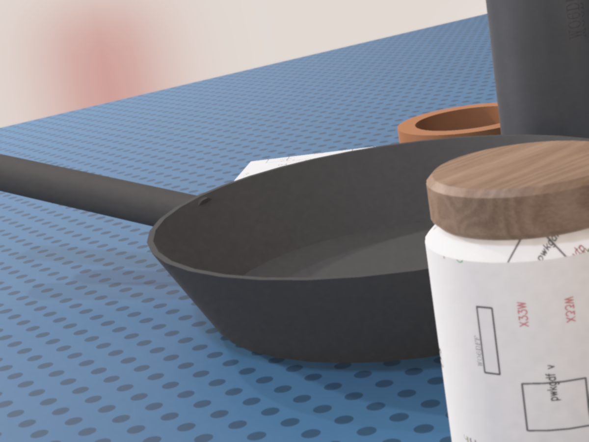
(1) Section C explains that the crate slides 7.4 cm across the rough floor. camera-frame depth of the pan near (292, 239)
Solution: 64.5 cm
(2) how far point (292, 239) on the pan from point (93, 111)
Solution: 73.6 cm
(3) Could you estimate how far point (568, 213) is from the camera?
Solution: 32.3 cm
